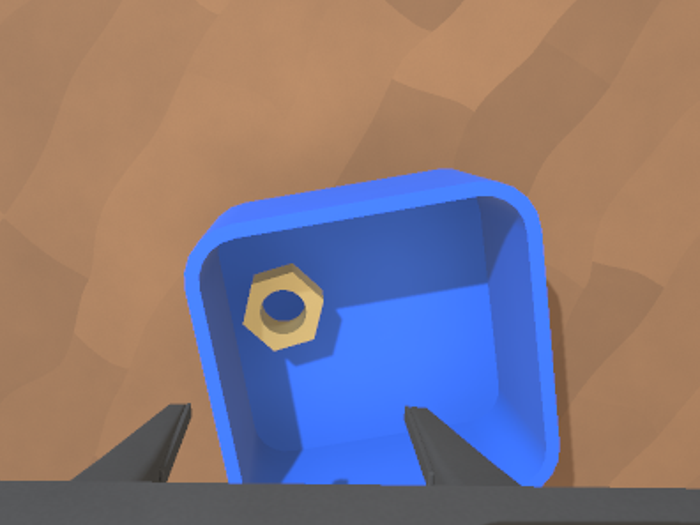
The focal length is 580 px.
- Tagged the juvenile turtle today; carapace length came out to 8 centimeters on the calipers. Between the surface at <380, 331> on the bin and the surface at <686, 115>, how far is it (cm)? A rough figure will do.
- Approx. 17 centimeters.
